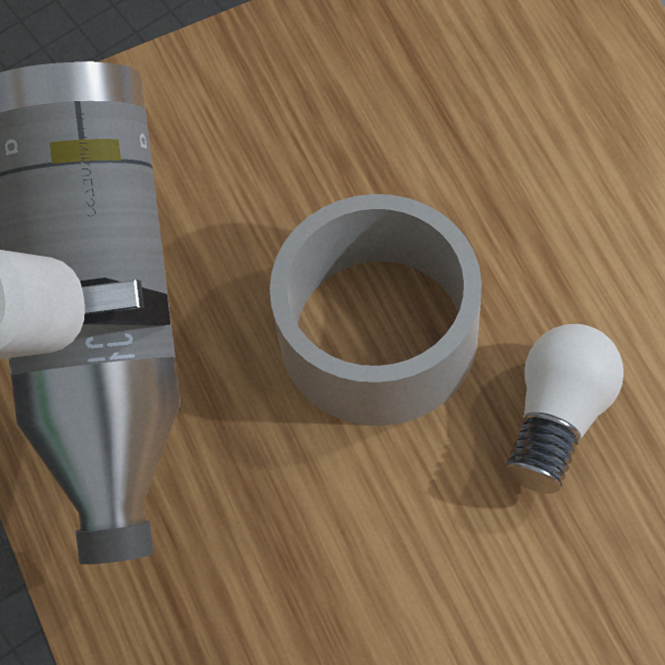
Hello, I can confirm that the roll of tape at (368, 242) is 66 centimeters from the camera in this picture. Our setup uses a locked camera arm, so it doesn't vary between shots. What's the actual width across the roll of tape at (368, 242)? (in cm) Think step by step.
Depth = 66.0 cm, as given
Endpoints: (273, 310), (479, 310)
Apparent span = 479 − 273 = 206 px
Focal length ≈ 1460 px
Physical span = depth × apparent span ÷ focal length = 66.0 × 206 ÷ 1460 = 9.3 cm
